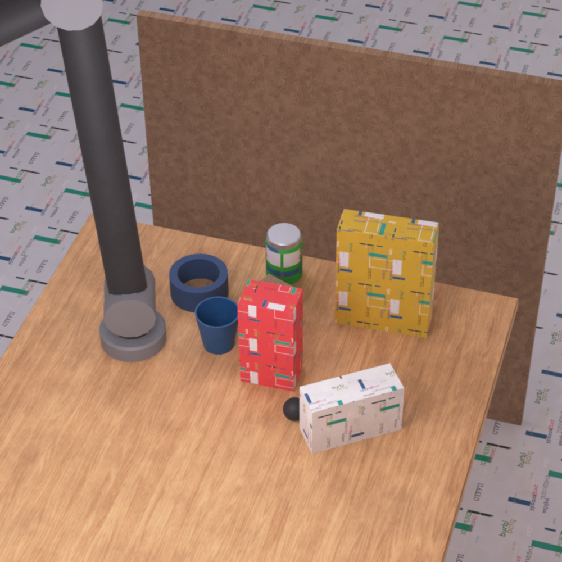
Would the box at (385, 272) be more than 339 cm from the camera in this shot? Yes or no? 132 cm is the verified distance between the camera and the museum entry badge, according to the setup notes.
no
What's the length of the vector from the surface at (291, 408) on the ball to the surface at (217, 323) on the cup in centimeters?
25 cm
